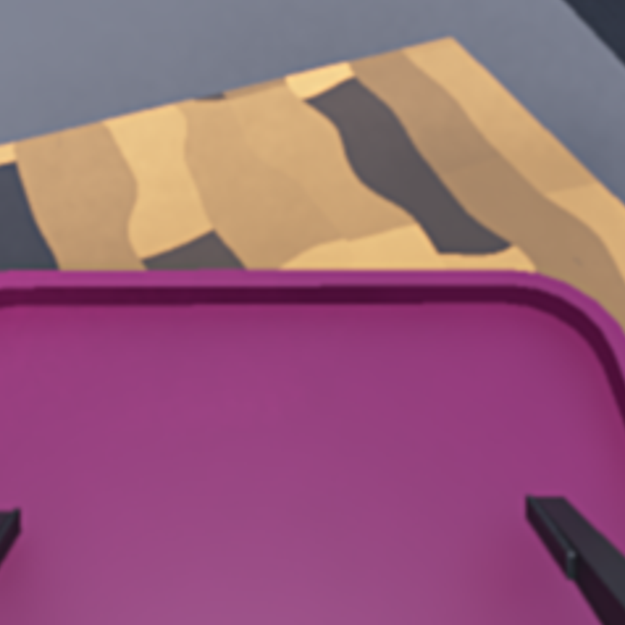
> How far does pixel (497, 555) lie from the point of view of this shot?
Around 17 centimetres.
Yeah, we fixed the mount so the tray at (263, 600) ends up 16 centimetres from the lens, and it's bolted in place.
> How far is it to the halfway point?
That would be 8 centimetres.
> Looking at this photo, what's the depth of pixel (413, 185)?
Depth: 23 centimetres.
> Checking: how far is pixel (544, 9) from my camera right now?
That's 30 centimetres.
